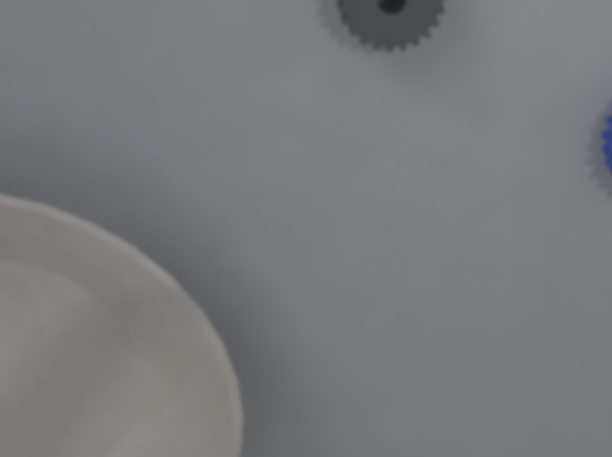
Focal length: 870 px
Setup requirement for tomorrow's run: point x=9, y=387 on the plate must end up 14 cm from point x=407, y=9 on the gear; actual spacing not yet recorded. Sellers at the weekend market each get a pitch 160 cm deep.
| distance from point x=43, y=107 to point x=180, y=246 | 6 cm |
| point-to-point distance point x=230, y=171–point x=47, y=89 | 6 cm |
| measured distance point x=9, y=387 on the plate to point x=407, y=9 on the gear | 19 cm |
